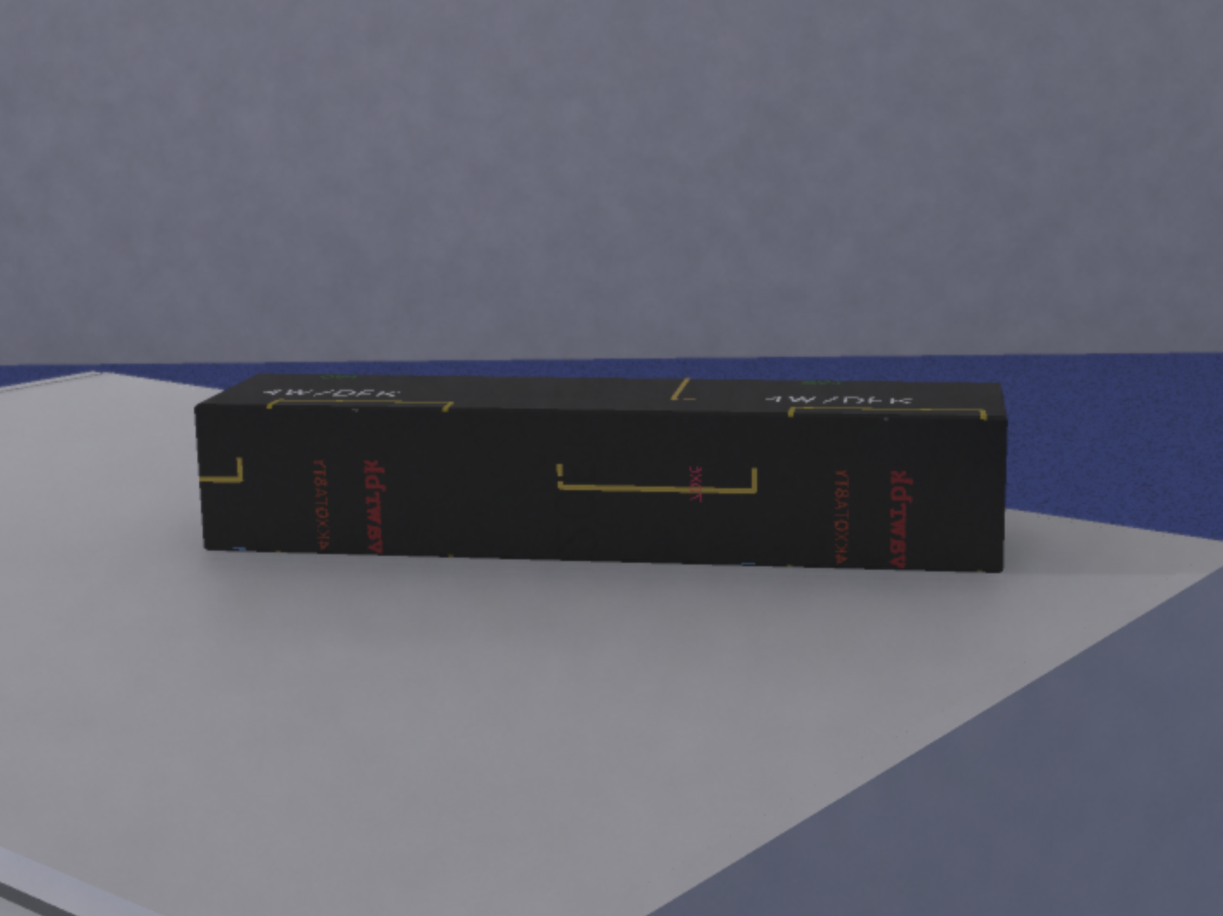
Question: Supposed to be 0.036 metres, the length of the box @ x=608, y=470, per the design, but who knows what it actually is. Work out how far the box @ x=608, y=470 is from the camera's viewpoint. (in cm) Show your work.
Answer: Actual size ≈ 20.4 cm
Edges: (198, 456), (1005, 478)
Apparent size = √((1005 - 198)² + (478 - 456)²) = 807 px
Focal length ≈ 1870 px
Depth = focal length · actual size / apparent size = 1870 · 20.4 / 807 = 47.3 cm
